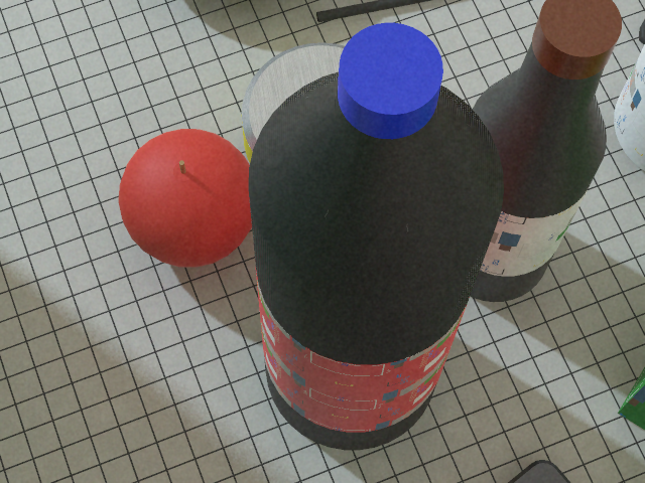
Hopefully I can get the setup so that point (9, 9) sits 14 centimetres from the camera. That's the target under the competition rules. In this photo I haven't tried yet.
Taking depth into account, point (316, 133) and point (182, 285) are 28.7 centimetres apart.
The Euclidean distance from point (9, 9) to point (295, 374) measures 31.2 centimetres.
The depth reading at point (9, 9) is 73.3 centimetres.
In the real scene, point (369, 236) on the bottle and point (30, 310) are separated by 30.9 centimetres, point to point.
